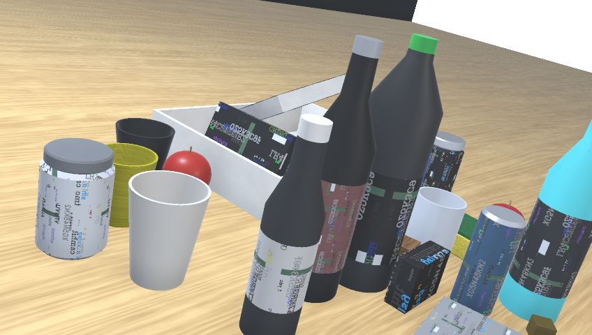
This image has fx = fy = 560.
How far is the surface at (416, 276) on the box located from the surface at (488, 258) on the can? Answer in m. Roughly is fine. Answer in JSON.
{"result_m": 0.09}
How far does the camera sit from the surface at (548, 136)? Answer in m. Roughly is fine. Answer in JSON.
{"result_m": 1.84}
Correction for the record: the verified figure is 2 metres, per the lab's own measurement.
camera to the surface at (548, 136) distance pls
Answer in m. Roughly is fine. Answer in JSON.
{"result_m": 2}
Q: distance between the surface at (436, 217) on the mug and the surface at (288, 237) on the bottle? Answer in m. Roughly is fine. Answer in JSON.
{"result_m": 0.36}
